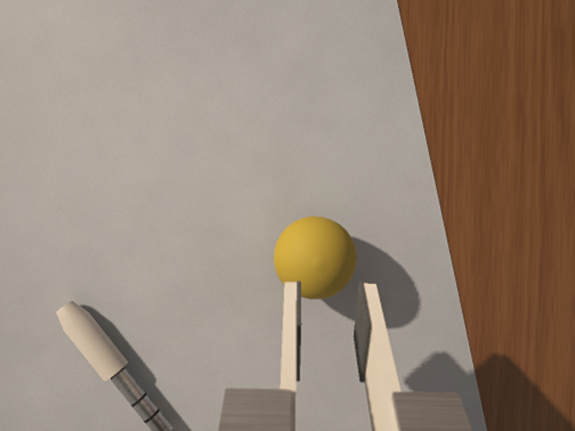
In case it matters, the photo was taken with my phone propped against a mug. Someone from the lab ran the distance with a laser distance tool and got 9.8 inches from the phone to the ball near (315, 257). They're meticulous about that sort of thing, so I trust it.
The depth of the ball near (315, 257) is 9.8 inches.
